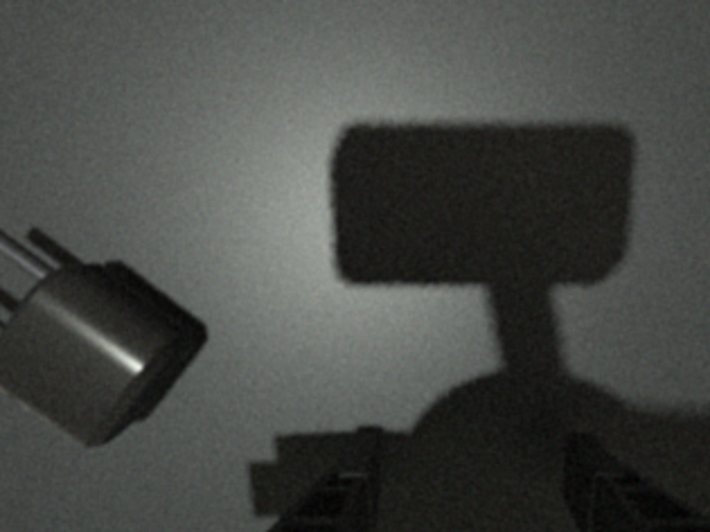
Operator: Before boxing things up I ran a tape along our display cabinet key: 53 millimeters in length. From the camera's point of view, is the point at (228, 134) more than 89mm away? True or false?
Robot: True
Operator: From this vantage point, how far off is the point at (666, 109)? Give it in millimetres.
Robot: 102mm
